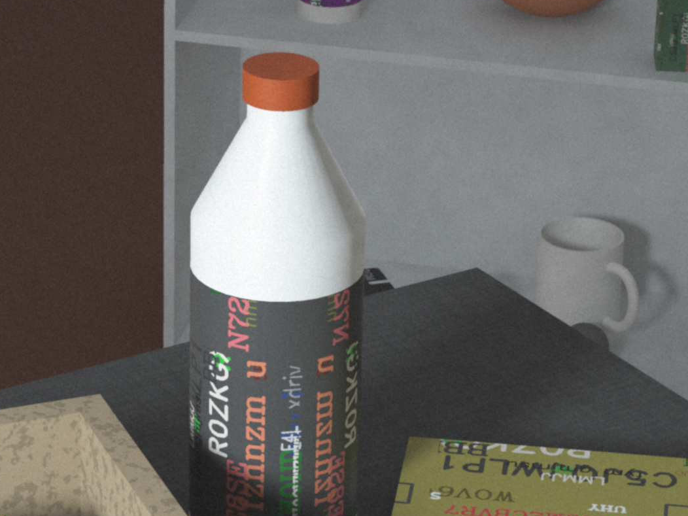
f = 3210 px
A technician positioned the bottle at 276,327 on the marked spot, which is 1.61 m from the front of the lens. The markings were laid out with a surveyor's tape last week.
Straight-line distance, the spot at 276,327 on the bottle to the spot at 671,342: 2.12 m.
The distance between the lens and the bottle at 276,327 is 1.61 m.
